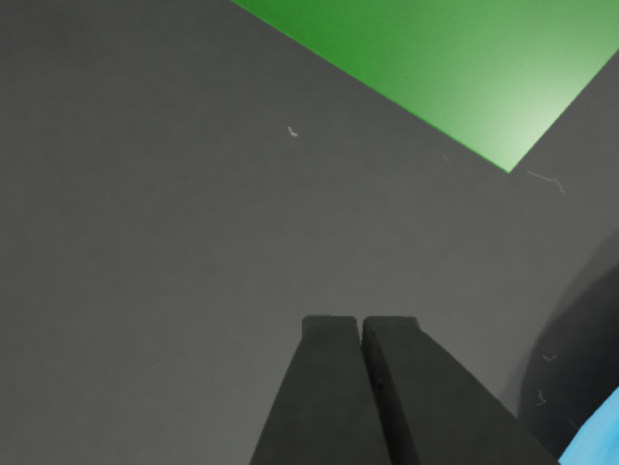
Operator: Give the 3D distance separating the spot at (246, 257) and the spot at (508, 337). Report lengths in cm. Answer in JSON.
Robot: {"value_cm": 10}
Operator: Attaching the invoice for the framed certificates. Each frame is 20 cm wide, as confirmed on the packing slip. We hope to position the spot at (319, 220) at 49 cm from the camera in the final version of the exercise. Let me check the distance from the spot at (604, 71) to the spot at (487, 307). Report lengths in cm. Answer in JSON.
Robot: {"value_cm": 8}
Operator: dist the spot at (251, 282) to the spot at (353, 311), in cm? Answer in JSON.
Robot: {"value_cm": 4}
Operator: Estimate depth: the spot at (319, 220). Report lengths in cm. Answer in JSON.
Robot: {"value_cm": 16}
